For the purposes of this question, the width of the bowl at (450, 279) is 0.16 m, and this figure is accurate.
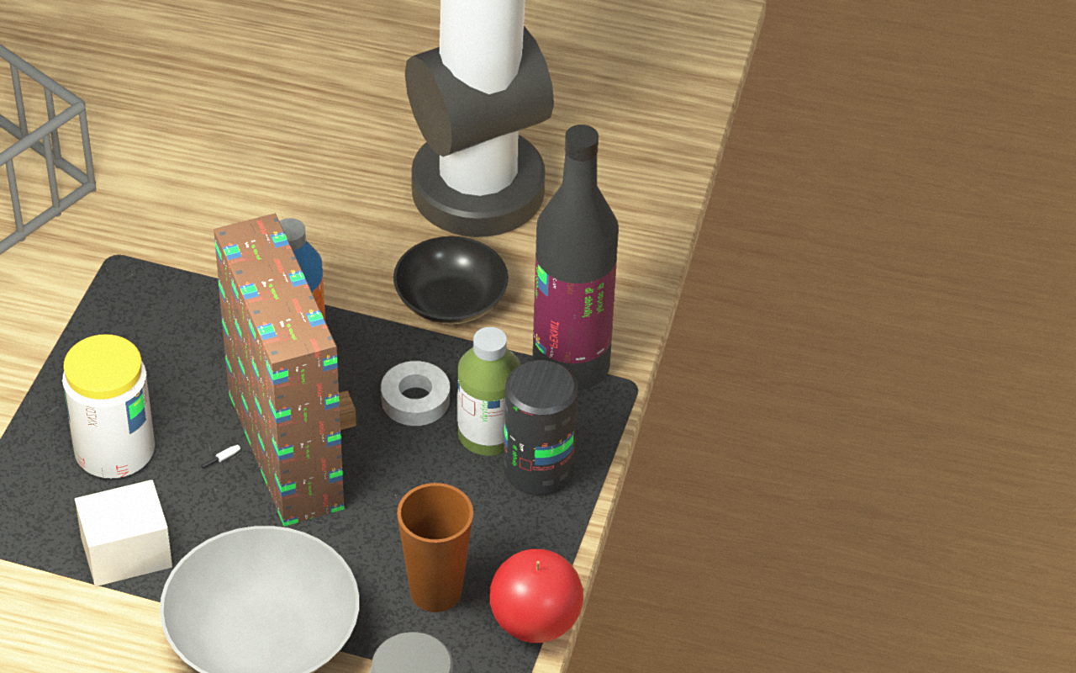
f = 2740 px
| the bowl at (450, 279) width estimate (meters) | 0.16 |
